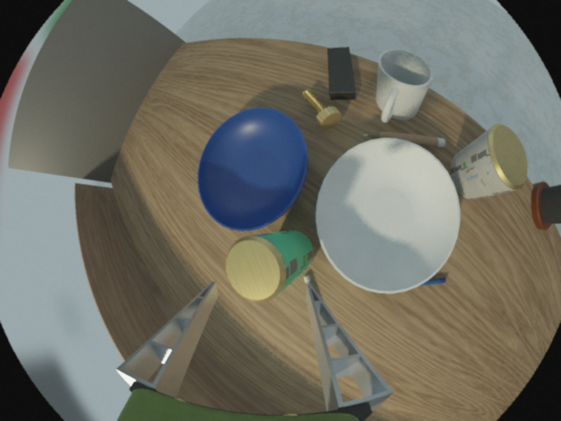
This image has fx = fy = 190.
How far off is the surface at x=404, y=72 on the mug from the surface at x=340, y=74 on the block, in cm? From the surface at x=340, y=74 on the block to the surface at x=404, y=72 on the mug it is 10.6 centimeters.
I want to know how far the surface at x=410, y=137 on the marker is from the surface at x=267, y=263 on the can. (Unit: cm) Between the surface at x=410, y=137 on the marker and the surface at x=267, y=263 on the can, the distance is 25 centimeters.
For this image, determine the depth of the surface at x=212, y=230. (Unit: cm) The camera is separated from the surface at x=212, y=230 by 34 centimeters.
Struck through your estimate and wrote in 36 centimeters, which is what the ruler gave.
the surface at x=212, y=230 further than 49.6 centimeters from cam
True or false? False
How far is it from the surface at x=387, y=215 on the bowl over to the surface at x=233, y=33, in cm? A string stretched from the surface at x=387, y=215 on the bowl to the surface at x=233, y=33 would measure 267.2 centimeters.
